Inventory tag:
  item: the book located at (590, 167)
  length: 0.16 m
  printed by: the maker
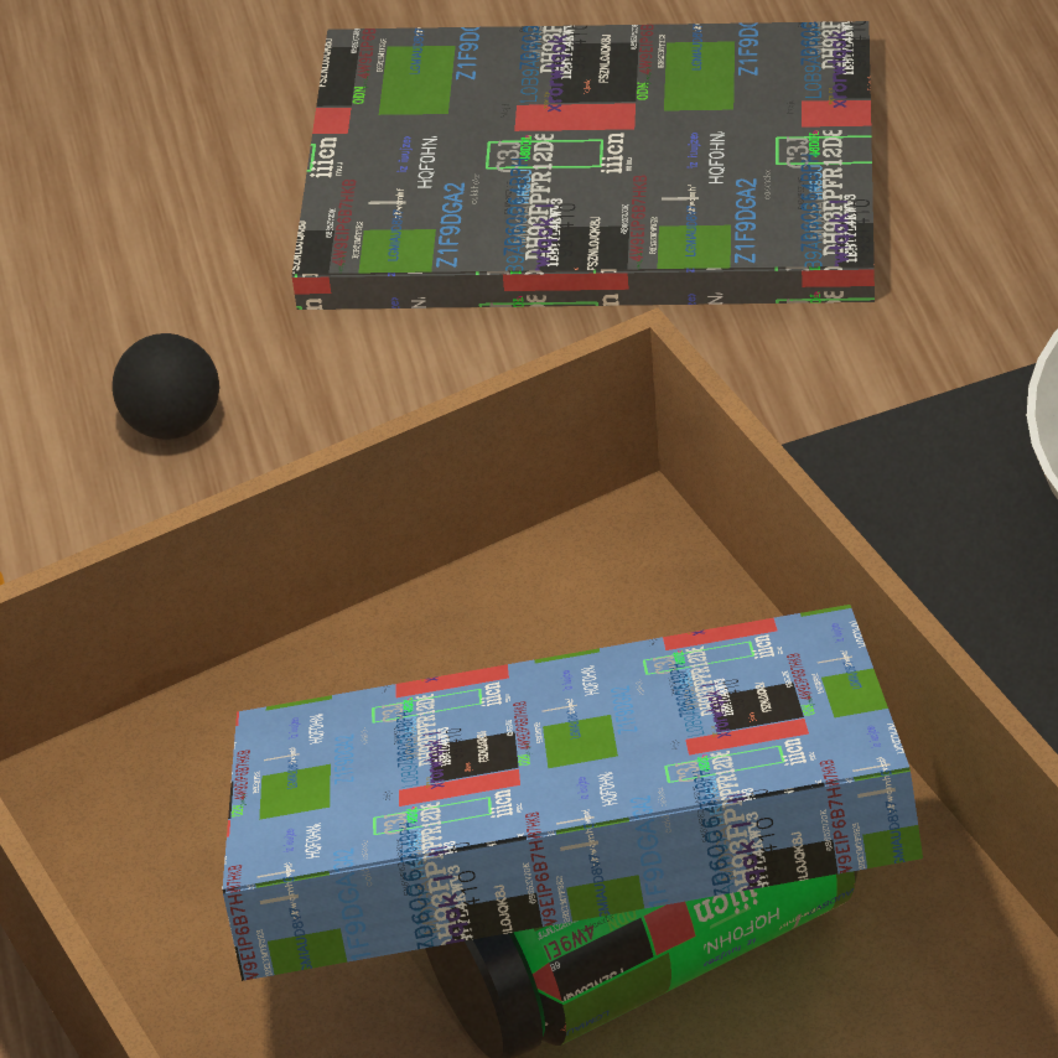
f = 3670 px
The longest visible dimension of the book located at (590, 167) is 0.16 m.
